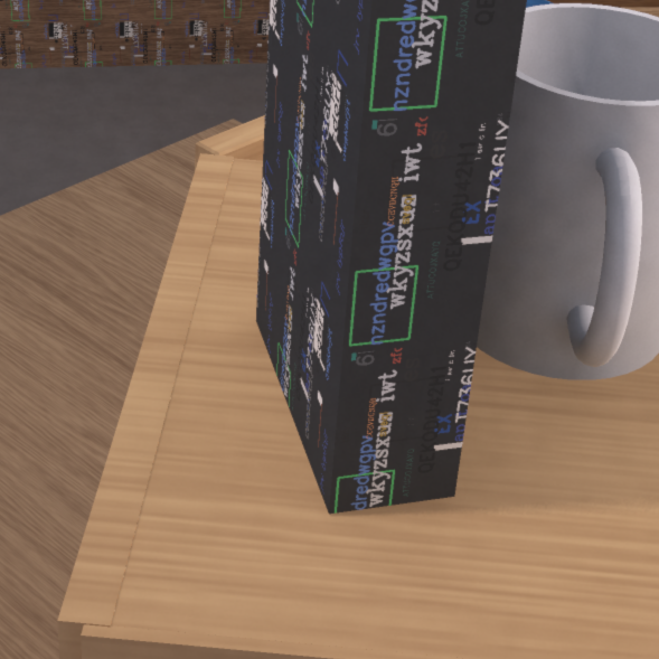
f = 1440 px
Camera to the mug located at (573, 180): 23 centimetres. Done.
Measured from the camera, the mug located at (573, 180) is 23 centimetres away.
